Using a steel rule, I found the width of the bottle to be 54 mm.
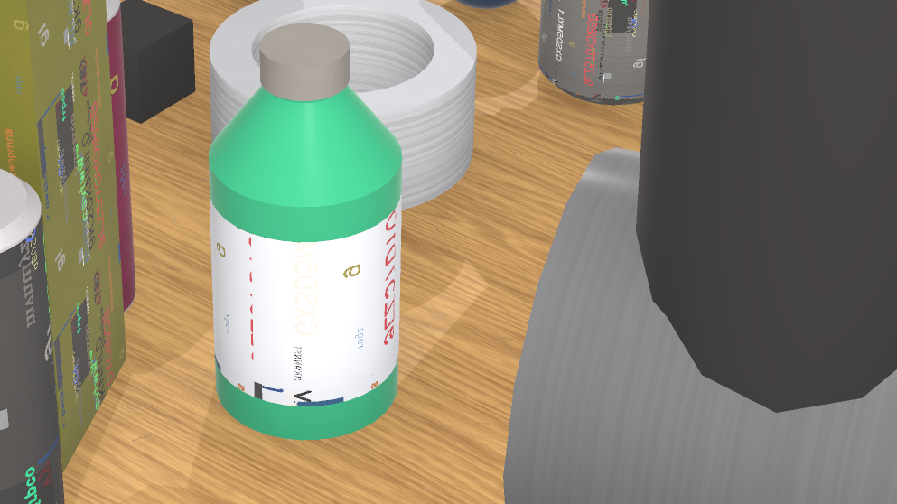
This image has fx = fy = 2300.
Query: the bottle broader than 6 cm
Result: No
